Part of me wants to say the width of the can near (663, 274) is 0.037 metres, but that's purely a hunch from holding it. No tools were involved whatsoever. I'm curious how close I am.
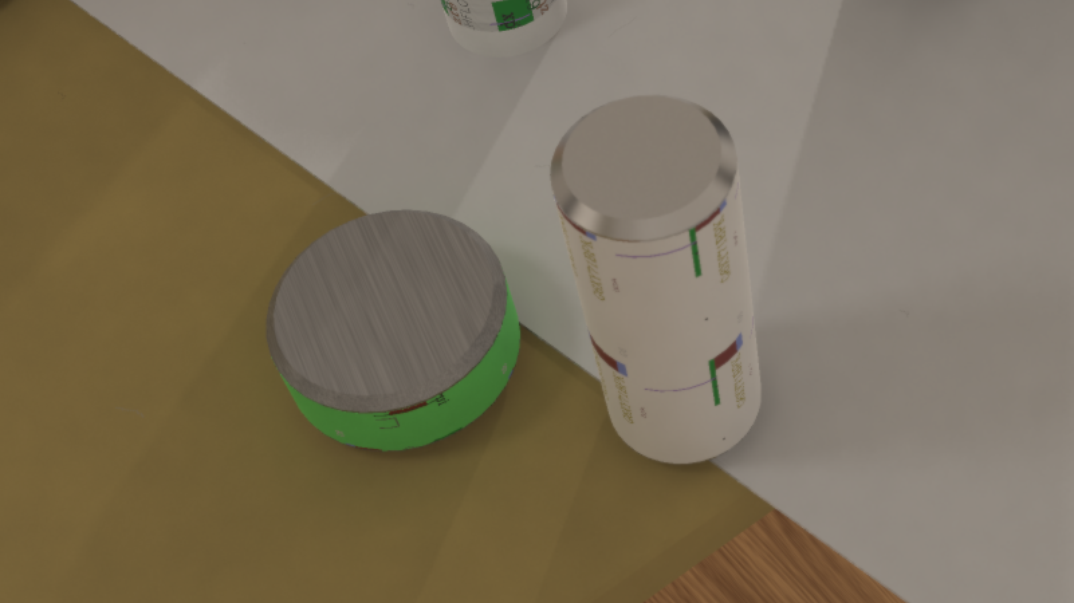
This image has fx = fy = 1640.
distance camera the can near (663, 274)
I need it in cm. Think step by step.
Actual size ≈ 5.1 cm
Endpoints: (581, 300), (747, 258)
Size in the image = sqrt((747 - 581)^2 + (300 - 258)^2) = 171 px
Distance = focal length * actual size / size in the image = 1640 * 5.1 / 171 = 48.9 cm
